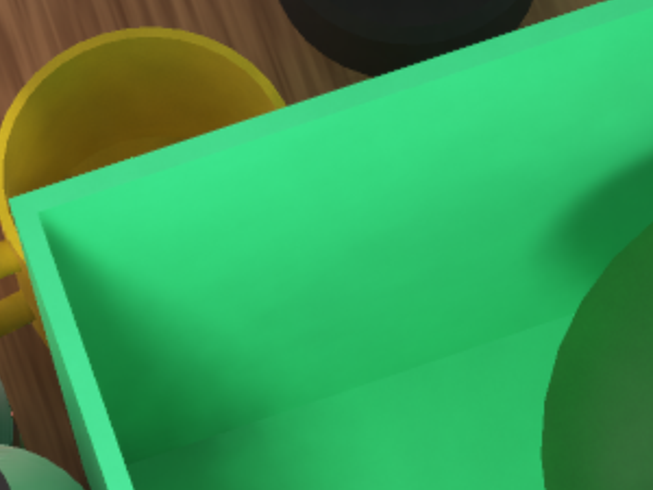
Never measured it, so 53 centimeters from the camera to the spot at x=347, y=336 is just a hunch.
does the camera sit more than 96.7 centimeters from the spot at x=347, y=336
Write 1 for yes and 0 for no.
0

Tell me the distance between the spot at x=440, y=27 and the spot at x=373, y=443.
12.6 centimeters

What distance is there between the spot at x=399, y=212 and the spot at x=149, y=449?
15 centimeters

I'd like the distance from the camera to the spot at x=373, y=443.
80.4 centimeters

